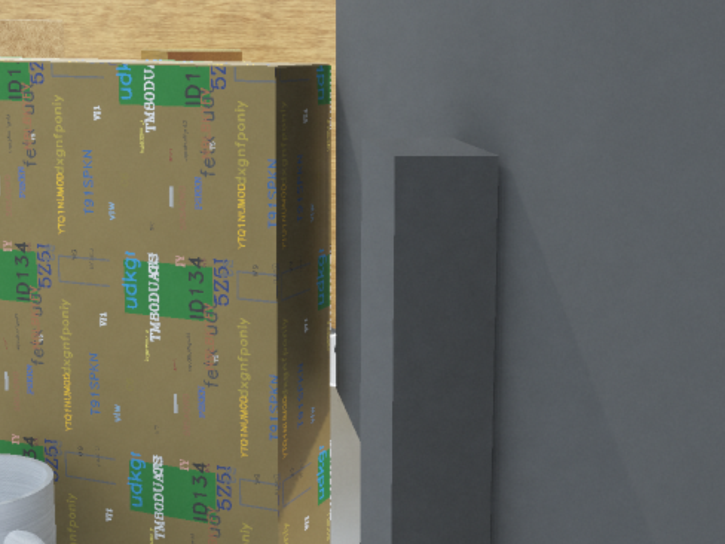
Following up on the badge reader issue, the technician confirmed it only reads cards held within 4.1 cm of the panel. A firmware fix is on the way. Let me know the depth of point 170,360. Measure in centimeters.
63.3 cm
